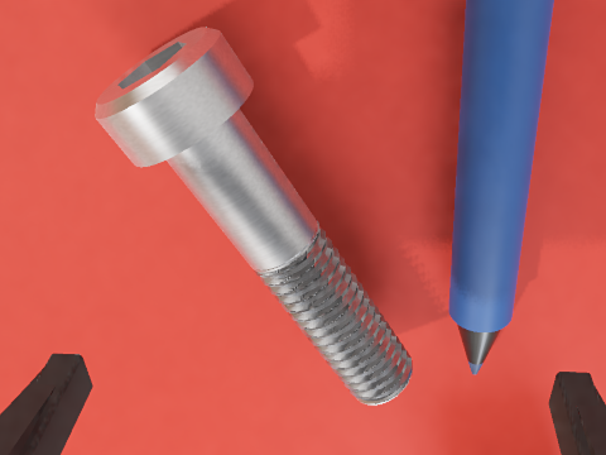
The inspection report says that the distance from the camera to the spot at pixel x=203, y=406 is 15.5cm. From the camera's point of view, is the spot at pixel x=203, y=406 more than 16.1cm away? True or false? False
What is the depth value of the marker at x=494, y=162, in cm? 9.9
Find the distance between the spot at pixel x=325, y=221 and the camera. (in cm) 12.3
